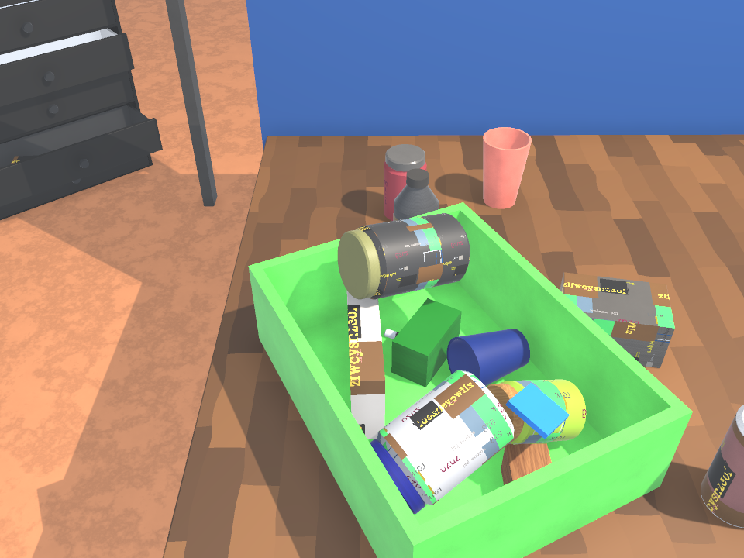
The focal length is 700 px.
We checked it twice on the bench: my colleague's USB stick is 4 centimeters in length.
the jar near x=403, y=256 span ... 15 centimeters
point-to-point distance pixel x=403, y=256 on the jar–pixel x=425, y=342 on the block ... 11 centimeters
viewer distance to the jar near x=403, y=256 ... 77 centimeters
